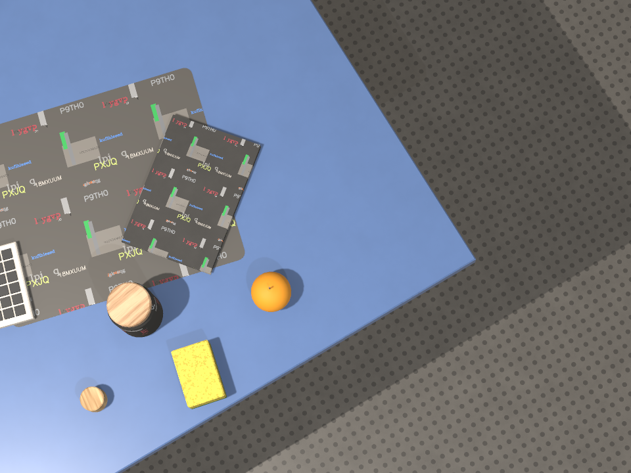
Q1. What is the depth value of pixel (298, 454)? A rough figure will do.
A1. 2.9 m

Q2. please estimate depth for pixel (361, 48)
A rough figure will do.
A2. 3.1 m

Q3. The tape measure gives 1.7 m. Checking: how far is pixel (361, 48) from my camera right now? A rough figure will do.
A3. 1.7 m

